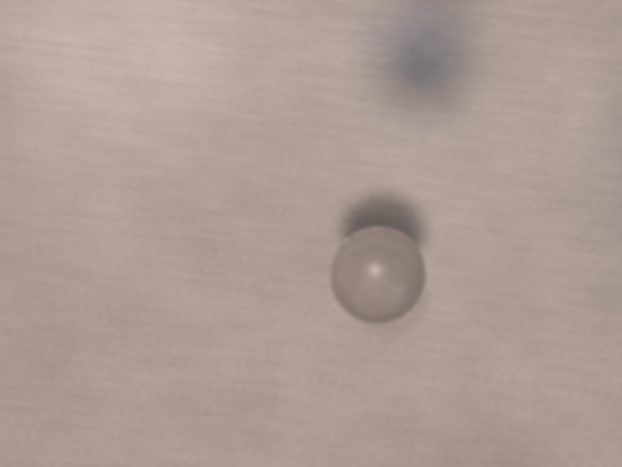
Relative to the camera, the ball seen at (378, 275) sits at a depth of 0.276 m.
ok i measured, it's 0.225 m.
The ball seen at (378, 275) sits 0.225 m from the camera.
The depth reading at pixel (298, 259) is 0.265 m.
